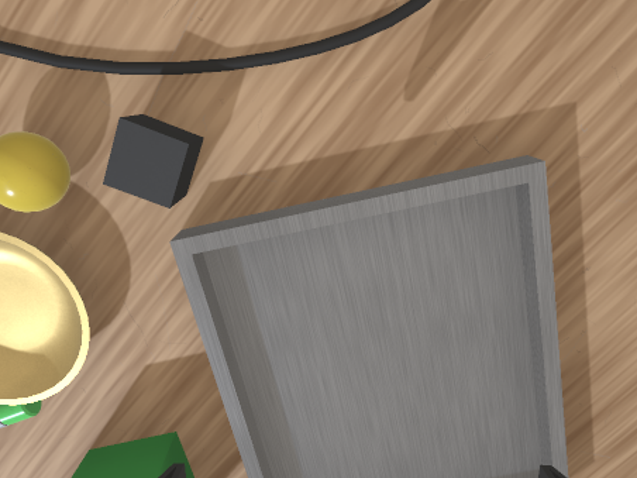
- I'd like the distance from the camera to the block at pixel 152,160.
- approximately 0.183 metres
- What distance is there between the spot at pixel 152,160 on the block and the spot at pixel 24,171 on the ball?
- approximately 0.044 metres
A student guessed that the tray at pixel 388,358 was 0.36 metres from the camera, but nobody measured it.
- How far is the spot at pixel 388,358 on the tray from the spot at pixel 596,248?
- approximately 0.103 metres
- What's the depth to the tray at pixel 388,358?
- approximately 0.23 metres
